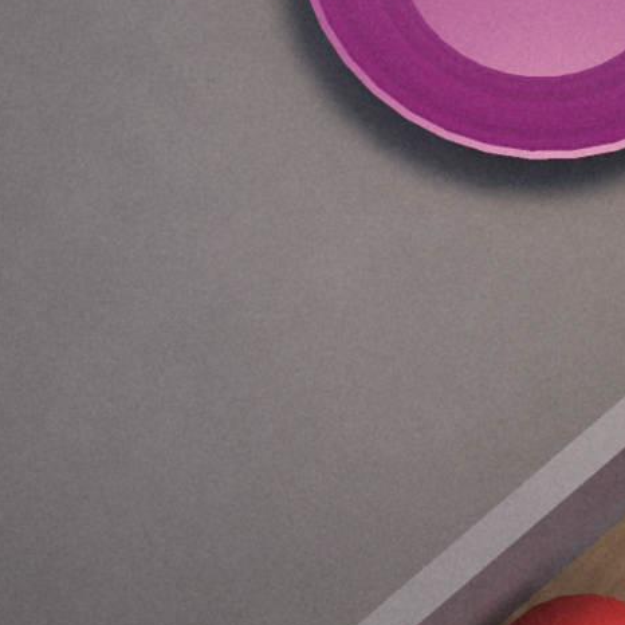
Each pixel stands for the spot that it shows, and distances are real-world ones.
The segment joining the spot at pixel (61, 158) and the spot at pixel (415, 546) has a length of 0.2 m.
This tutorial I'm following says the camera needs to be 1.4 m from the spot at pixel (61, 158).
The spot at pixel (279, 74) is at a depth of 1.29 m.
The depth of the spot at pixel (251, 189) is 1.28 m.
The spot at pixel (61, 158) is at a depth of 1.28 m.
